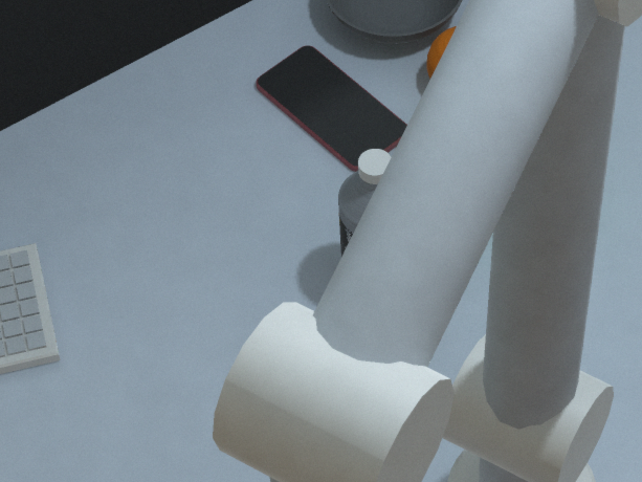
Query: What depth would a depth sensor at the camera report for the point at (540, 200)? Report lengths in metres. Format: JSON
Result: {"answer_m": 1.5}
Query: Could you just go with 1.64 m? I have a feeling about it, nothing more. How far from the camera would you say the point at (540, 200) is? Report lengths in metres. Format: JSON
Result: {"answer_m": 1.5}
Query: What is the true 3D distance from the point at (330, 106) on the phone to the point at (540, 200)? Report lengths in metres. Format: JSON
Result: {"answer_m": 0.7}
